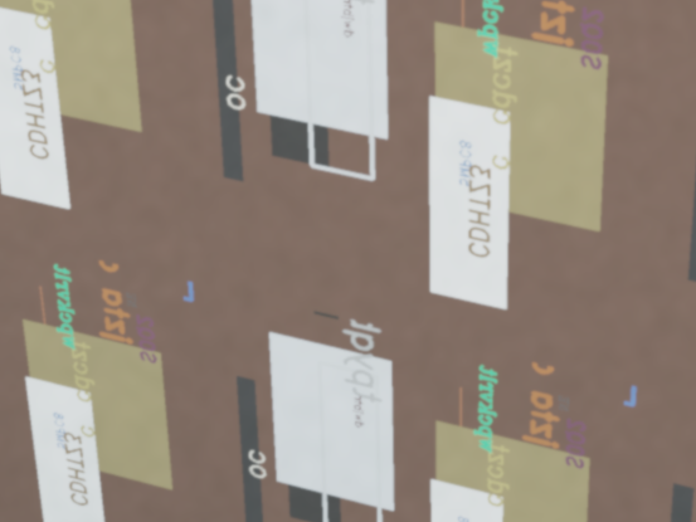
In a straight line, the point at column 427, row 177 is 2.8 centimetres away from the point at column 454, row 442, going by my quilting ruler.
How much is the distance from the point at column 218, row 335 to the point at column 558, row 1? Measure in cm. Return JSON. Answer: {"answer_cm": 5.2}
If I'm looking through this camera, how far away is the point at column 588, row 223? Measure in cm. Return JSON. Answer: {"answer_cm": 20.8}
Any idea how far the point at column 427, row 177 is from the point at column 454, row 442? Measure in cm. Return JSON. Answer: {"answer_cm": 2.8}
